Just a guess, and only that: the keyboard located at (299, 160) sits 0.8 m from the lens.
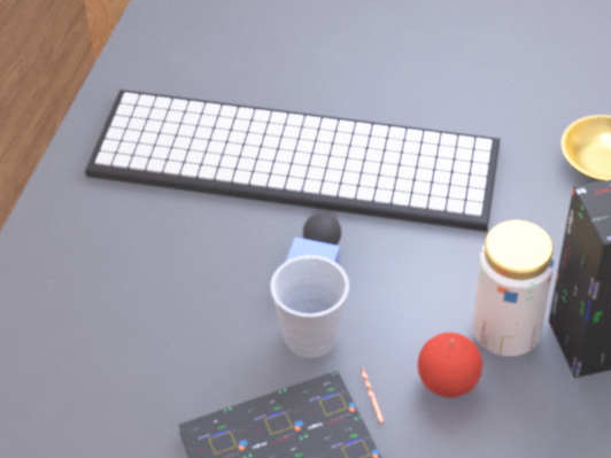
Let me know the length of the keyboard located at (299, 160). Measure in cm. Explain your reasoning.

Depth ≈ 146.5 cm
Edge pixels: (102, 131), (493, 185)
Size in pixels = √((493 - 102)² + (185 - 131)²) = 395 px
Focal length ≈ 1360 px
Real size = depth · size in pixels / focal length = 146.5 · 395 / 1360 = 42.5 cm
